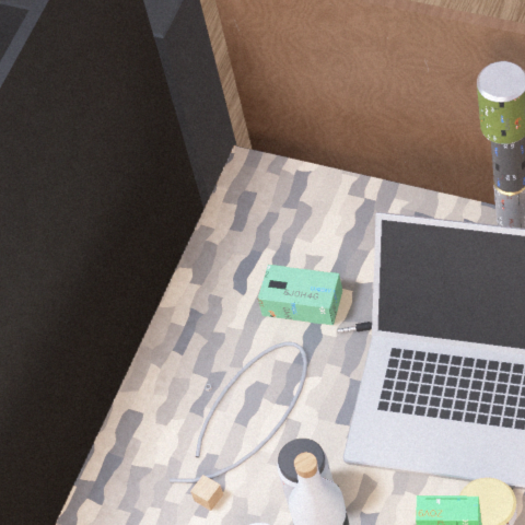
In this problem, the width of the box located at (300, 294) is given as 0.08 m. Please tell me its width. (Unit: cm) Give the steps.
Real size ≈ 8.0 cm (given)
Answer: 8.0 cm
